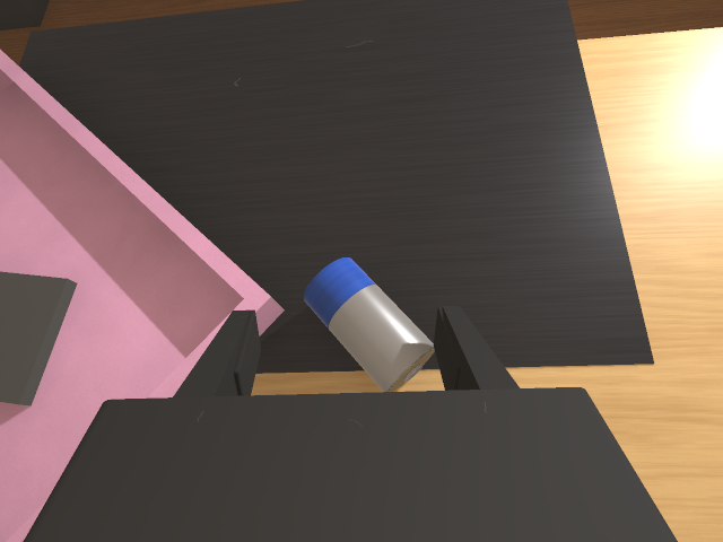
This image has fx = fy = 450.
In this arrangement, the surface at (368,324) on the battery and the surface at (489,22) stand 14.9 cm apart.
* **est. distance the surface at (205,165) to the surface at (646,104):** 17.5 cm.
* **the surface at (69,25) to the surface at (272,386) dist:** 123 cm.
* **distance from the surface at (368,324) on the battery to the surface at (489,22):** 14.9 cm.
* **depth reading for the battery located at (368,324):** 13.2 cm.
